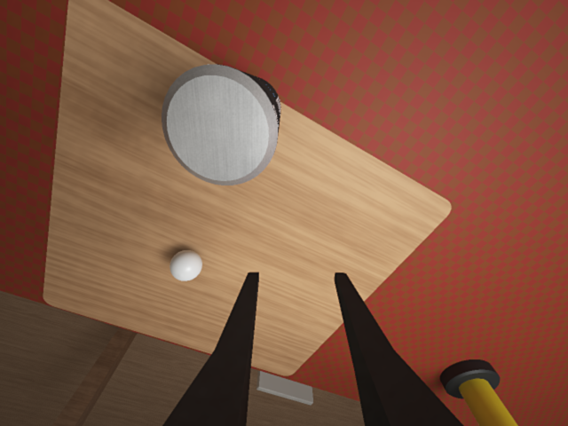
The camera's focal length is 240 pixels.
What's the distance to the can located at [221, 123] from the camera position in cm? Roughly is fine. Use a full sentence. The depth of the can located at [221, 123] is 10cm.
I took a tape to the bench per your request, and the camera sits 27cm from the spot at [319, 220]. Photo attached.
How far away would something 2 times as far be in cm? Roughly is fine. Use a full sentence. Going by the figure you gave, it's 54cm.
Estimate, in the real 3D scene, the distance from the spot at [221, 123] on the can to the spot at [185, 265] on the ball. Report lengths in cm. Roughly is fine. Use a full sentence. The distance from the spot at [221, 123] on the can to the spot at [185, 265] on the ball is 20cm.
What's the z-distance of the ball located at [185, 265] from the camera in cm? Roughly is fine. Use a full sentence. The z-distance from the camera to the ball located at [185, 265] is 26cm.
